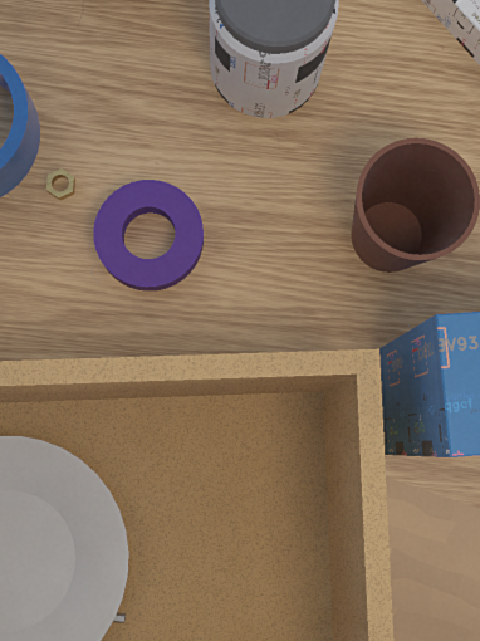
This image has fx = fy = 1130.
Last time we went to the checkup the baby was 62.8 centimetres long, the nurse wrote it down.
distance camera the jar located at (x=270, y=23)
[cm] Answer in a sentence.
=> The jar located at (x=270, y=23) is at a depth of 58.4 centimetres.
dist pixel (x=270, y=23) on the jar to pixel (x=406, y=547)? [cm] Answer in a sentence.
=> Between pixel (x=270, y=23) on the jar and pixel (x=406, y=547), the distance is 31.9 centimetres.
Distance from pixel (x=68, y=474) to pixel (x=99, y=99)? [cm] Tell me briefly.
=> As the crow flies, pixel (x=99, y=99) to pixel (x=68, y=474) is 23.1 centimetres.
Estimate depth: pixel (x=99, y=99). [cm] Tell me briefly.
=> The camera sees pixel (x=99, y=99) at a depth of 71 centimetres.
